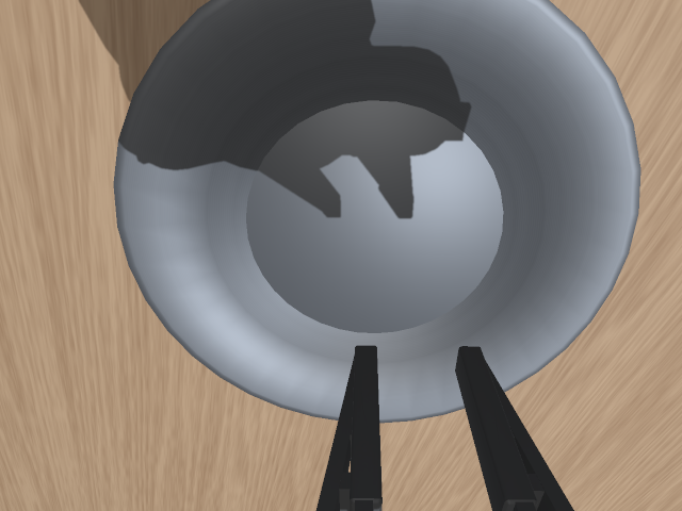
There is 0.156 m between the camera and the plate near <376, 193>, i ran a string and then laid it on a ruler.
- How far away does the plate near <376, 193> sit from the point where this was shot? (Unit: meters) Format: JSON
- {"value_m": 0.156}
